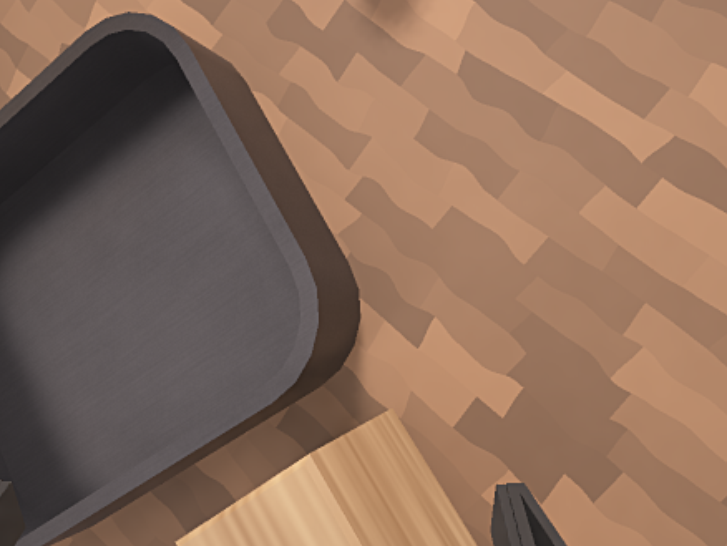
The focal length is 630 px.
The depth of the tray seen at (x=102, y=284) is 8.3in.
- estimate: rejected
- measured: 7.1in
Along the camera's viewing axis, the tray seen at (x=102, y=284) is 7.1in out.
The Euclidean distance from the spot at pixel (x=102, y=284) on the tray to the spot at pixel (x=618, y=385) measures 5.5in.
